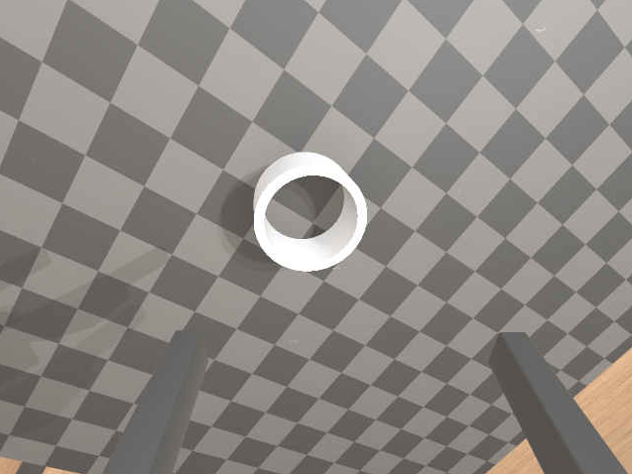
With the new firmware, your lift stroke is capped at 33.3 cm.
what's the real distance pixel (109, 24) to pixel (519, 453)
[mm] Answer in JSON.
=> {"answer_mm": 2579}
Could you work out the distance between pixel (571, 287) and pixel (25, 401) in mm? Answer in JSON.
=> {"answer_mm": 625}
